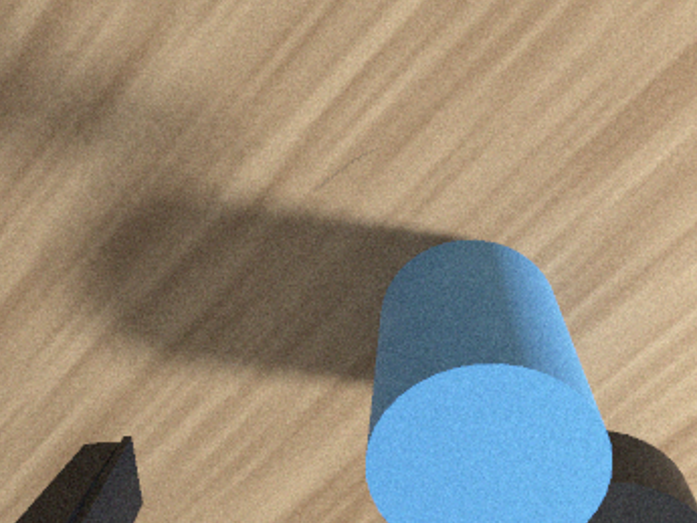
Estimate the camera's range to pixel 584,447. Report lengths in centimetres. roughly 12.1 centimeters
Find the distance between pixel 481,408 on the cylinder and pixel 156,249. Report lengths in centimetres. roughly 9.1 centimeters
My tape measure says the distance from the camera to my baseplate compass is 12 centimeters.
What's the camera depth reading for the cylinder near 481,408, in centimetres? roughly 12 centimeters
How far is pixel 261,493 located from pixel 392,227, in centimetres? roughly 8.8 centimeters
